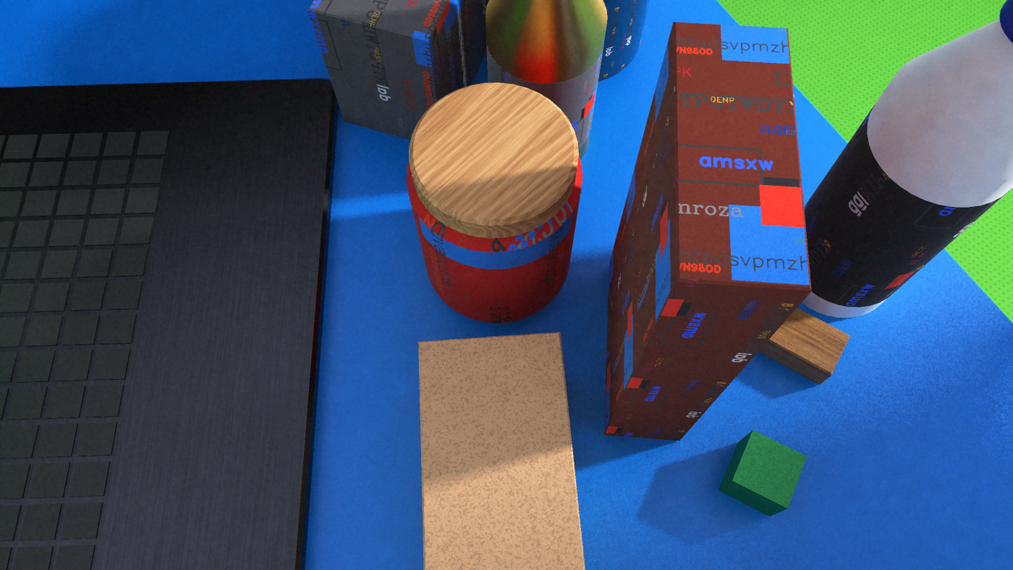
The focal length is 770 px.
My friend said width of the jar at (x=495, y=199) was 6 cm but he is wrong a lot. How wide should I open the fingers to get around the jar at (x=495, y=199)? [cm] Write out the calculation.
Distance ≈ 33.6 cm
Endpoints: (411, 202), (578, 202)
Span in pixels = 578 - 411 = 167 px
Actual span = distance · span in pixels / focal length = 33.6 · 167 / 770 = 7.3 cm
